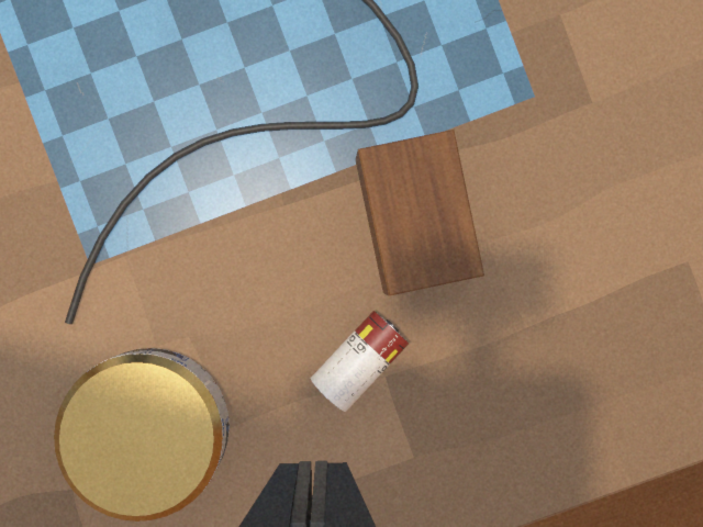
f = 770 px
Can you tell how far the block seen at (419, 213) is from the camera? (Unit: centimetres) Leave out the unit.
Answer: 38.6
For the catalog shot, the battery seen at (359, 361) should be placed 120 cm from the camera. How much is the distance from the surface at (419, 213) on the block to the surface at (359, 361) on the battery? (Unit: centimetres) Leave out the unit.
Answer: 8.2
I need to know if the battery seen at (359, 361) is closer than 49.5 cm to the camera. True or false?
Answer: true
